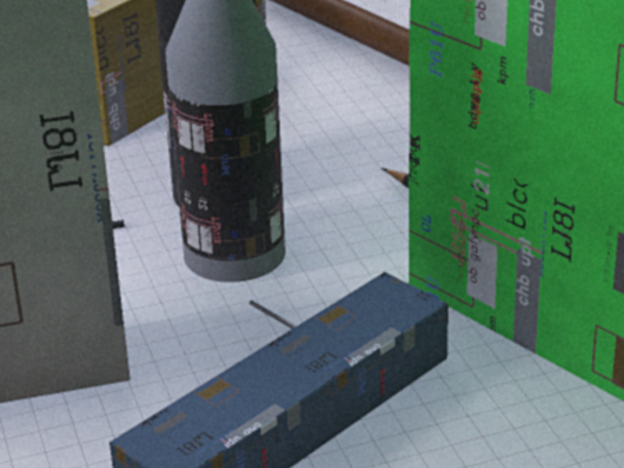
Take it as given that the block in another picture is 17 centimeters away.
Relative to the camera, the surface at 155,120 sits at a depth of 104 centimeters.
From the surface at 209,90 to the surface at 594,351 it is 24 centimeters.
